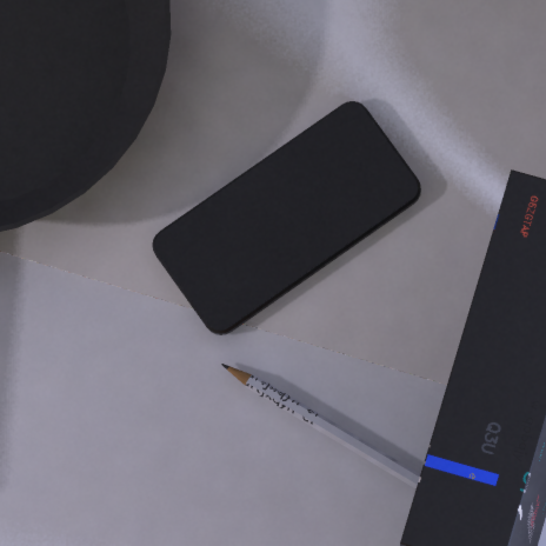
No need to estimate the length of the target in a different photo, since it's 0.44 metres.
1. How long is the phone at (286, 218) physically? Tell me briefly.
It comes to about 0.14 metres.
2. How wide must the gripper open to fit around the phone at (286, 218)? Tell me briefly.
The phone at (286, 218): about 0.07 metres.
